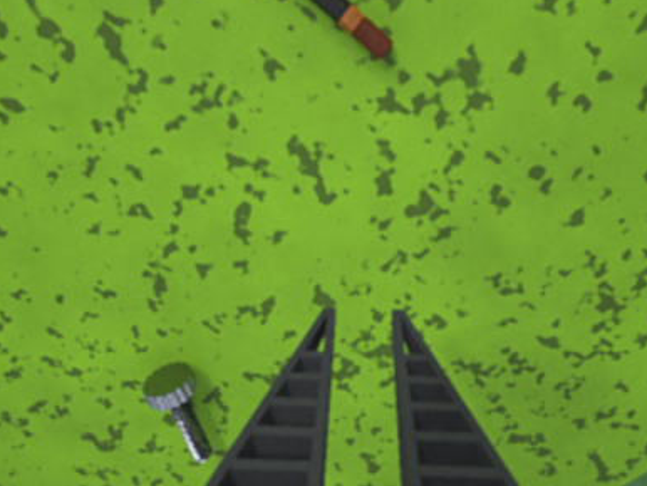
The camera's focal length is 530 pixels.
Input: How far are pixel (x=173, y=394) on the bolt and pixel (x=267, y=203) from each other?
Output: ~100 mm.
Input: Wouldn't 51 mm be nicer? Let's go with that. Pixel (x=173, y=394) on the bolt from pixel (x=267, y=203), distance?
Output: ~100 mm.
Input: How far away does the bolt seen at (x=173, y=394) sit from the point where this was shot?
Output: ~246 mm.
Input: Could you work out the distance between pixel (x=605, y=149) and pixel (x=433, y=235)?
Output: ~73 mm.
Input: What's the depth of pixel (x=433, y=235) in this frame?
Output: ~220 mm.
